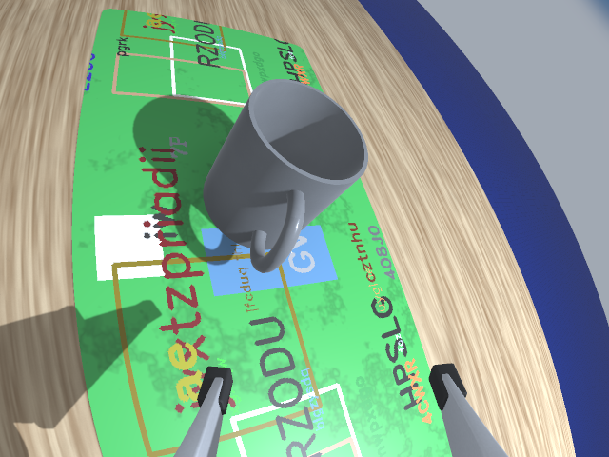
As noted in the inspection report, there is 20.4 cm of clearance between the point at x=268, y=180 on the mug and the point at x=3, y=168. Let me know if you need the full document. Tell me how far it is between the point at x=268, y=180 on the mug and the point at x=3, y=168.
20.4 cm
